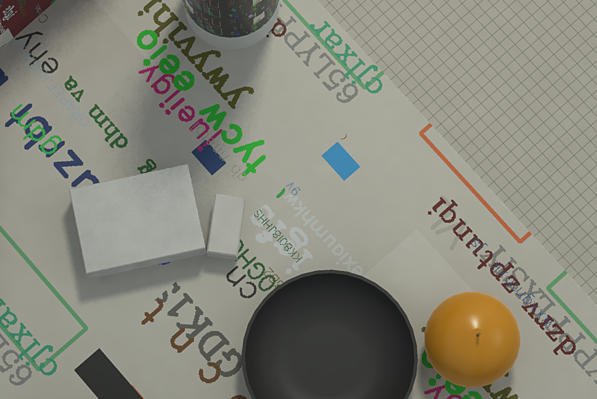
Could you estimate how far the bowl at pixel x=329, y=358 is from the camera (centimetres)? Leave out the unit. 145
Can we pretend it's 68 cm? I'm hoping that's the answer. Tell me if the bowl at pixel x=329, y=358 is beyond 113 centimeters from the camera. yes
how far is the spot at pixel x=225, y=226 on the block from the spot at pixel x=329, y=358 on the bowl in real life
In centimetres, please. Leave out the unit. 15
